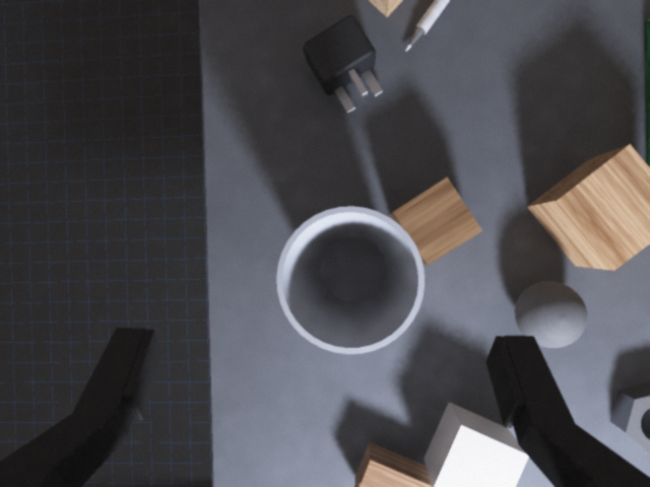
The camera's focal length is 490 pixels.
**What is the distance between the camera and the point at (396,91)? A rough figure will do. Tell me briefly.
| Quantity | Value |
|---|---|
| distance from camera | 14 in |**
That's 14 in.

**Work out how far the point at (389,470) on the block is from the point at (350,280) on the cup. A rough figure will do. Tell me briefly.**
It comes to 5 in.

